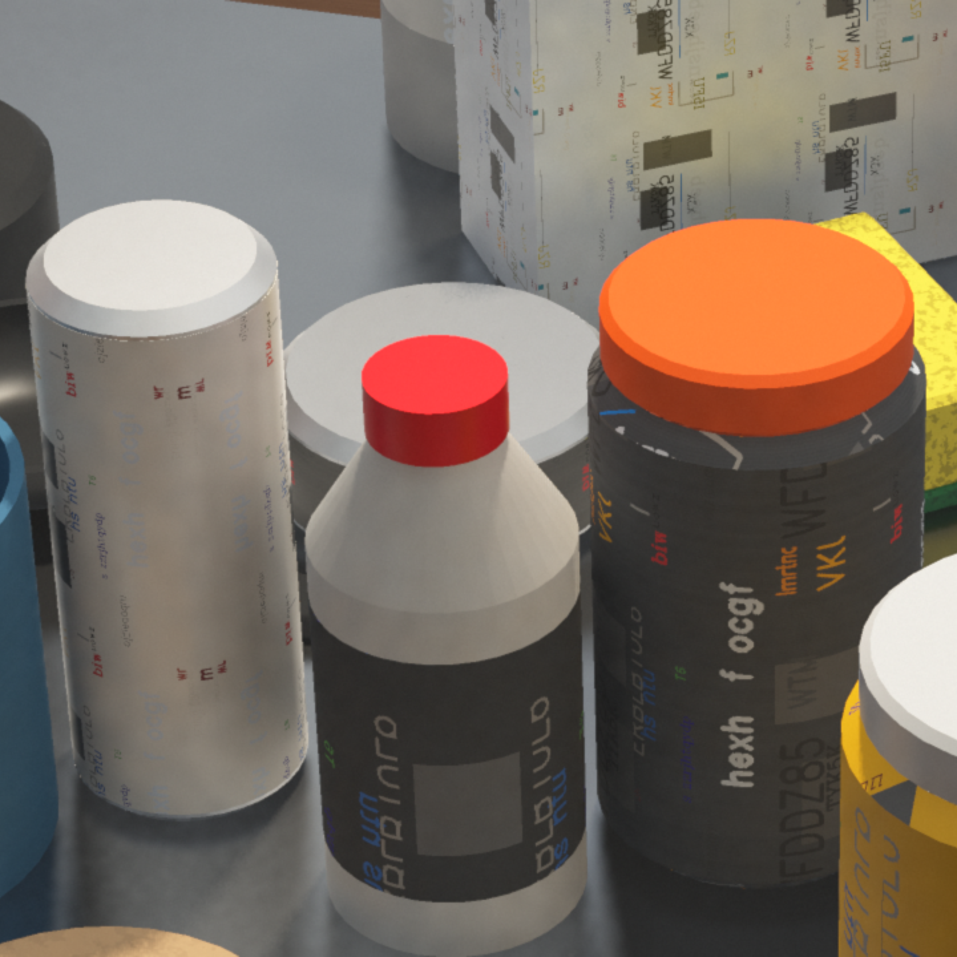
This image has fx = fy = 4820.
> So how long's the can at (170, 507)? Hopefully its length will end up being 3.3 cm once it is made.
approximately 14 cm
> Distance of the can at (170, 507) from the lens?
approximately 102.2 cm
